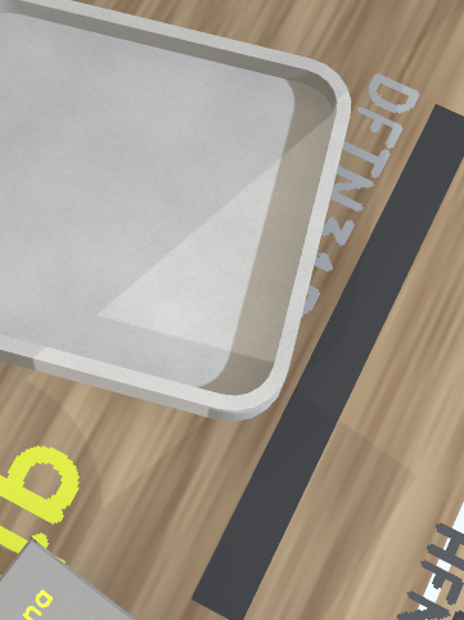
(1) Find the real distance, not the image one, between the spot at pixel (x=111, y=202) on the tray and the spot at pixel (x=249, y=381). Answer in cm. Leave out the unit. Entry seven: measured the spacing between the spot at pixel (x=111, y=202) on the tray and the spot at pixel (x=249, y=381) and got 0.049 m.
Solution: 4.9
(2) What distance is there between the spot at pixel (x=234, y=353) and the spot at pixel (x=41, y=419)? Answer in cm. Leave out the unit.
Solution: 4.2
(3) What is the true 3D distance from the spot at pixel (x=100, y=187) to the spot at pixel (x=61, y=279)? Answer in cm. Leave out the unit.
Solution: 2.3
